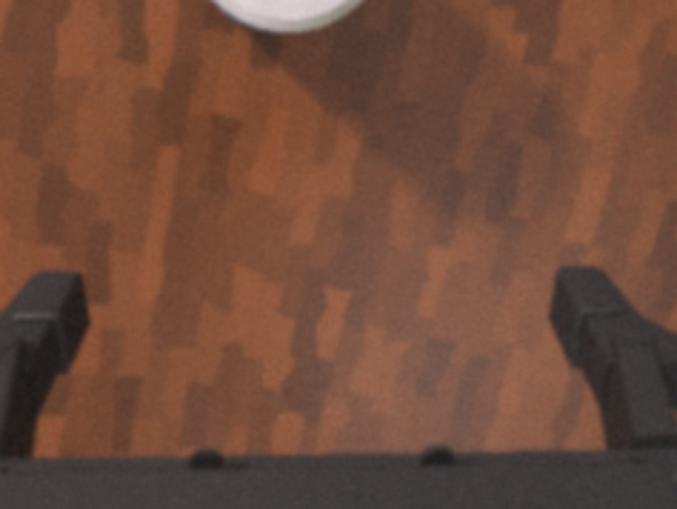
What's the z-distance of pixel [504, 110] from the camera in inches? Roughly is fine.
16
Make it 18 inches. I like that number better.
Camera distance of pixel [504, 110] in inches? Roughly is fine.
16
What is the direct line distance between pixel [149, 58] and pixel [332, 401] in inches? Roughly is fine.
8
